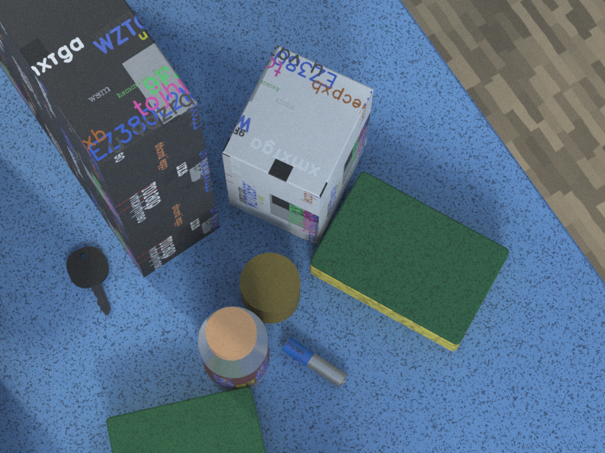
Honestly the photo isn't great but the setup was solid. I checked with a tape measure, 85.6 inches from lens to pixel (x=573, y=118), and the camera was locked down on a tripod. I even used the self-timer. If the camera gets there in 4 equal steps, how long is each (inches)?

21.4 inches.

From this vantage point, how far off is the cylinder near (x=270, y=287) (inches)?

46.5 inches.

